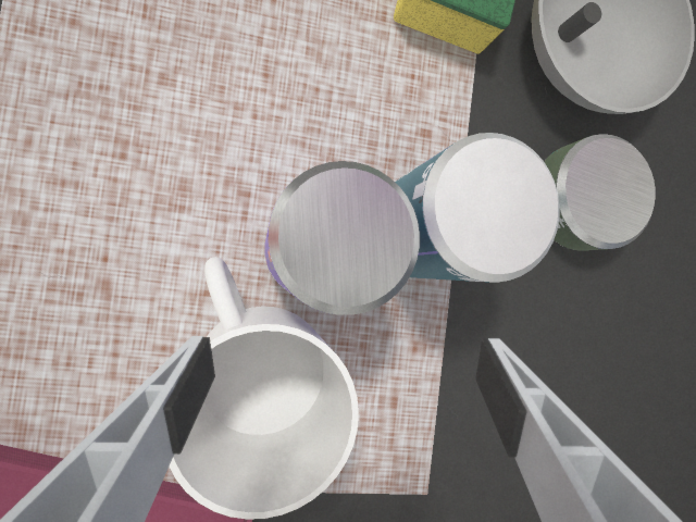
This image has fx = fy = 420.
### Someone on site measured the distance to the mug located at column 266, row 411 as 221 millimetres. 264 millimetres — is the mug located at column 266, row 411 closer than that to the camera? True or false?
True.

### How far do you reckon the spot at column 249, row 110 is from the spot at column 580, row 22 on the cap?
198 millimetres.

